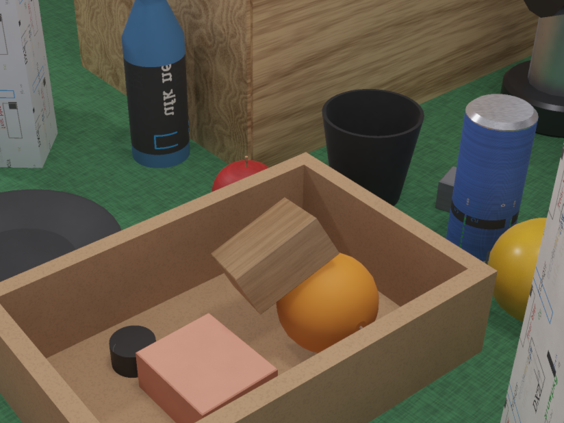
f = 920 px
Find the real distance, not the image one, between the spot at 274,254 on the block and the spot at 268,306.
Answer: Around 0.037 meters.
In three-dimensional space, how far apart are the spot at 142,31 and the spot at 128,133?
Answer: That's roughly 0.154 meters.
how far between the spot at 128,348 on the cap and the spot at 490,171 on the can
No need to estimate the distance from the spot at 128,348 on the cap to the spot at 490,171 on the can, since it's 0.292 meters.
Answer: 0.292 meters
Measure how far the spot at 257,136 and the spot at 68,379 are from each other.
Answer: I get 0.297 meters.
